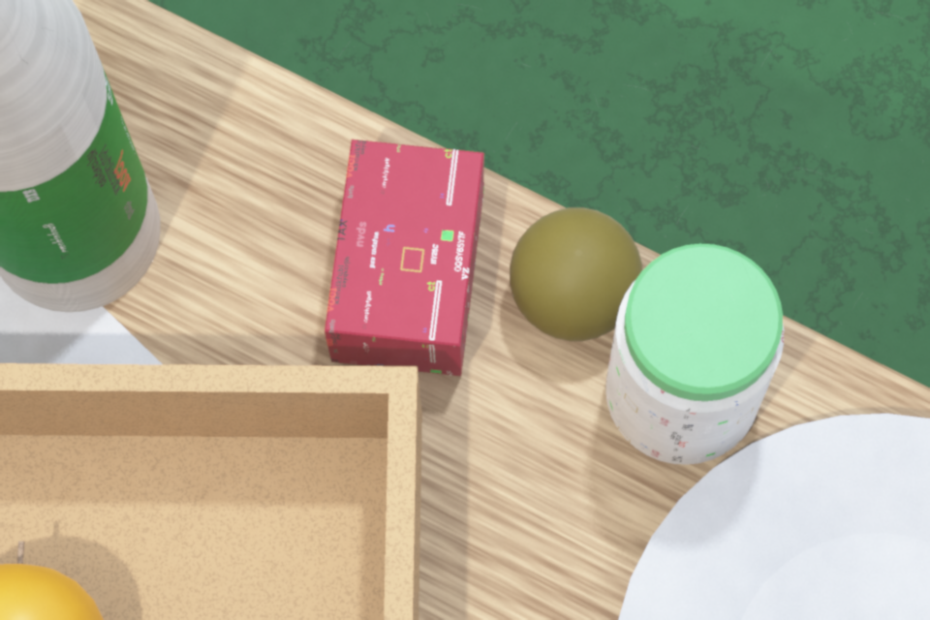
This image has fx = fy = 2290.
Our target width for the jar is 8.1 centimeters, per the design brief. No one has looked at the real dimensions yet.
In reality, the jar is 6.3 centimeters wide.
